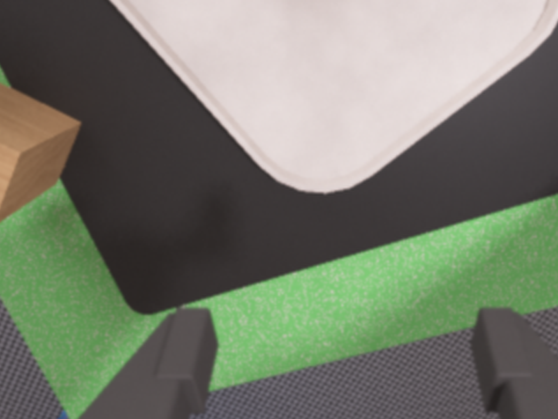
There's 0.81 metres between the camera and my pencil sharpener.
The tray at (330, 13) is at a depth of 0.37 metres.
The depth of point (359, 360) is 1.47 metres.
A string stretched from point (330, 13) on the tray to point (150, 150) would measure 0.17 metres.
